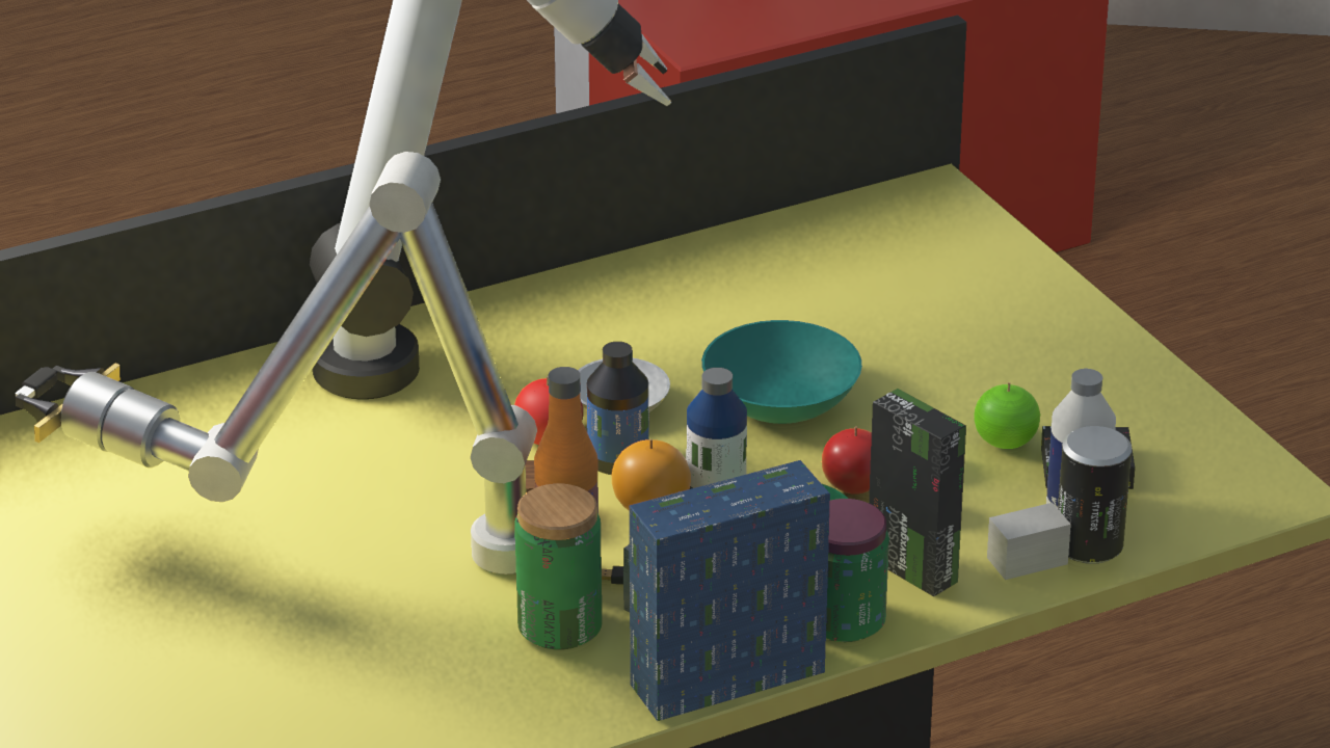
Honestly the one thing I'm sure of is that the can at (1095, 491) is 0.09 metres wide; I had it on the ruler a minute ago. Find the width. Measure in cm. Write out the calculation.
True span = 9.0 cm (as stated)
There's nothing to calculate: the width is 9.0 cm.
